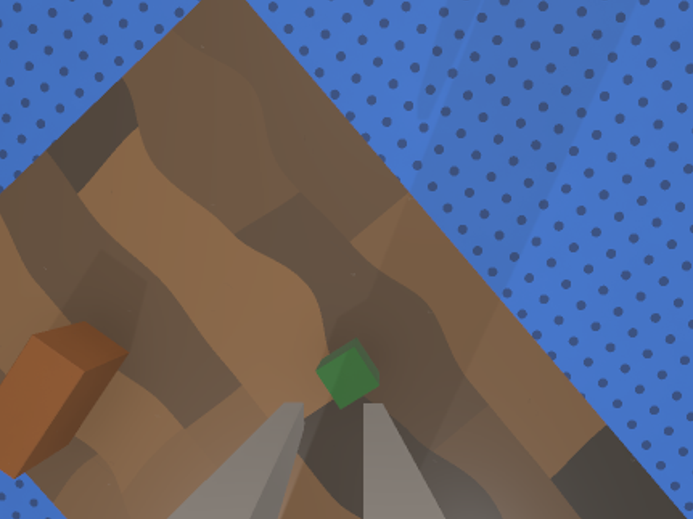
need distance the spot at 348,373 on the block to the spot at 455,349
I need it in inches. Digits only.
2.8
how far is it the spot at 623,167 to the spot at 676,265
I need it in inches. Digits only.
2.6
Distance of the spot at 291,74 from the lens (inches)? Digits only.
10.8
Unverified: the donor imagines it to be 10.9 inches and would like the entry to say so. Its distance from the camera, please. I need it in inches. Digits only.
10.8
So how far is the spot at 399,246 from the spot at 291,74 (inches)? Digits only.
4.8
